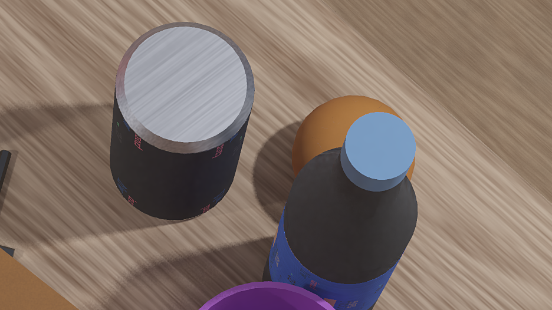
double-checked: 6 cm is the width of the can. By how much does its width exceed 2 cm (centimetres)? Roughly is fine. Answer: 4 cm
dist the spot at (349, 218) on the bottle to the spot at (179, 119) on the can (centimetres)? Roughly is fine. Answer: Approximately 10 cm
